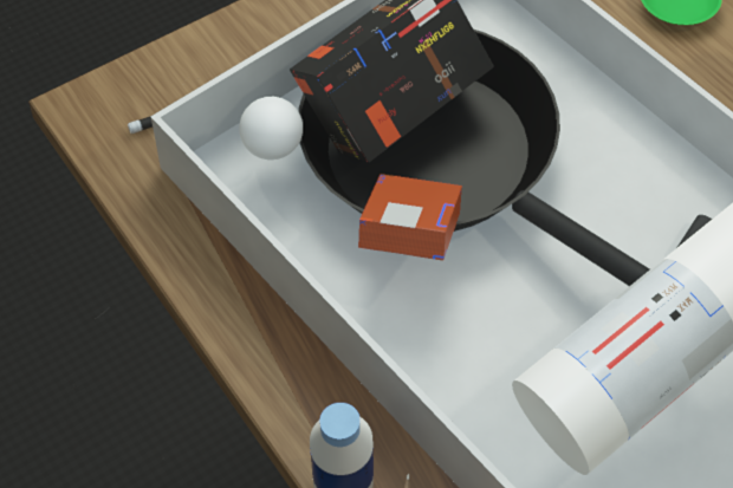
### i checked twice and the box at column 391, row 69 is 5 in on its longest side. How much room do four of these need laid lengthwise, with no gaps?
Going by the figure you gave, it's 20 in.

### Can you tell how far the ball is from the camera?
The camera is 43.1 in from the ball.

